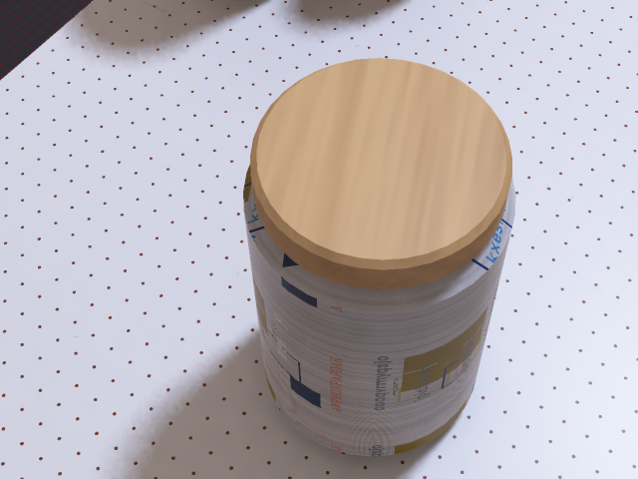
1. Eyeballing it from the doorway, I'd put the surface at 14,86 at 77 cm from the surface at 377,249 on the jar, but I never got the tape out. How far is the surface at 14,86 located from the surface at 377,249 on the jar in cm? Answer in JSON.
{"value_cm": 27.2}
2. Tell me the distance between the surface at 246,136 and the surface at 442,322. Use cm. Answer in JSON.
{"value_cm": 19.3}
